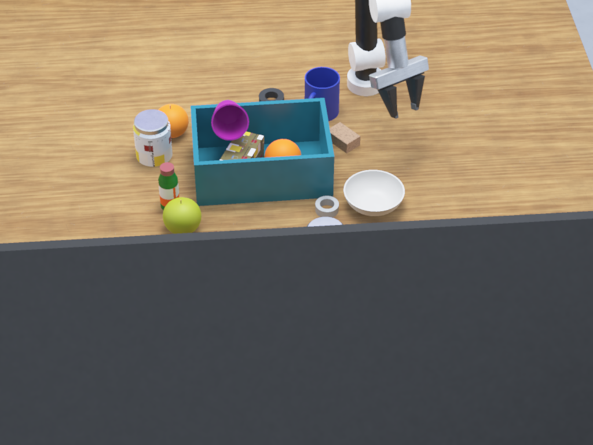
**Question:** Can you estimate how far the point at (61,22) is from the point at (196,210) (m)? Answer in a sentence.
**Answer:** The segment joining the point at (196,210) and the point at (61,22) has a length of 0.85 m.

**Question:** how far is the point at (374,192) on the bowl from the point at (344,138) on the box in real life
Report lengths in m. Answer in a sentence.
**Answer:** Measured in 3D, the distance from the point at (344,138) on the box to the point at (374,192) on the bowl is 0.17 m.

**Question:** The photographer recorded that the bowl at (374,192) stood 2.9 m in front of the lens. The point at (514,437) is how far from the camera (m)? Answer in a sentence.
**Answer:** Measured from the camera, the point at (514,437) is 2.81 m away.

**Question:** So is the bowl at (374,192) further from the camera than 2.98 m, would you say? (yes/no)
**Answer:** No.

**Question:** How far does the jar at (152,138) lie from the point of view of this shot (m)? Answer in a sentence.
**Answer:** The distance between the lens and the jar at (152,138) is 2.9 m.

